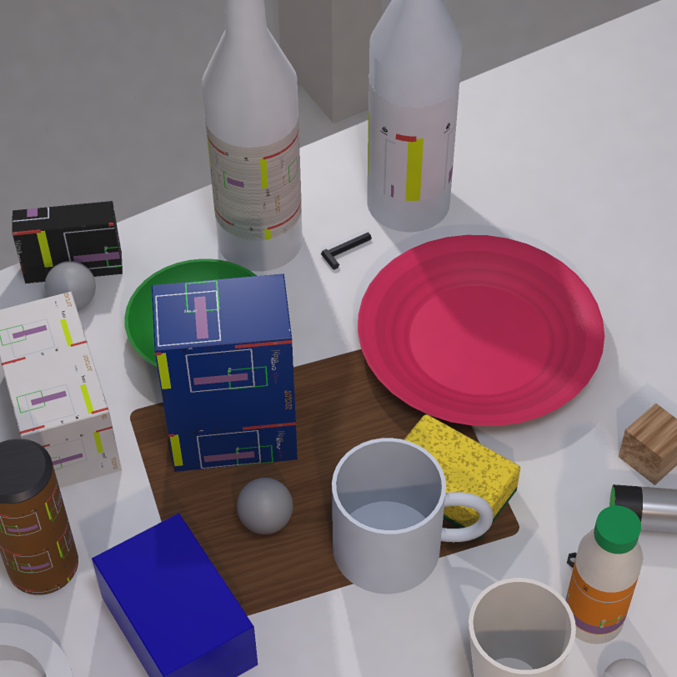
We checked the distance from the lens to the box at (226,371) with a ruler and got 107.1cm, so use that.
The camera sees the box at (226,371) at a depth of 107.1cm.
